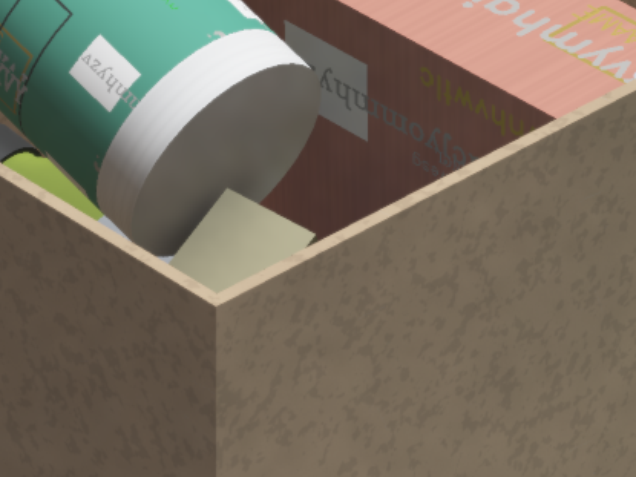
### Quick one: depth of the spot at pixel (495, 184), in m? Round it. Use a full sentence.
Relative to the camera, the spot at pixel (495, 184) sits at a depth of 1.4 m.

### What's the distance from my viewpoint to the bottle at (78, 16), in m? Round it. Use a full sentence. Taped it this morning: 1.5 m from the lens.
The depth of the bottle at (78, 16) is 1.5 m.

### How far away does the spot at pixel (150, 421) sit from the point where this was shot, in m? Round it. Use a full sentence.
The distance from the camera to the spot at pixel (150, 421) is 1.4 m.

